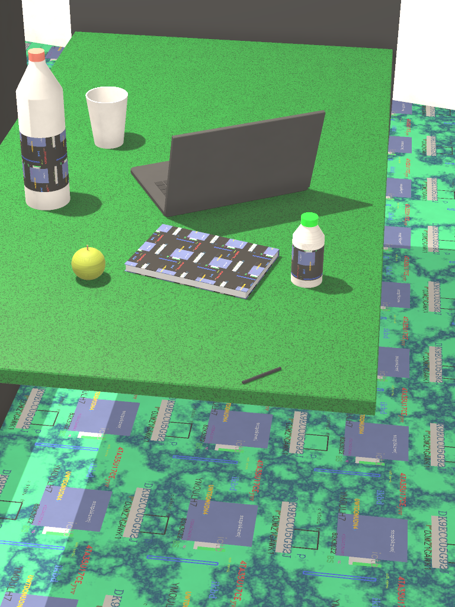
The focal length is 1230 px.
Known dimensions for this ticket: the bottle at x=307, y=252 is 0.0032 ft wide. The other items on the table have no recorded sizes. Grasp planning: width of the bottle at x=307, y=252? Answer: That 0.0032 ft doesn't fit this picture. I'd estimate 0.2 ft.
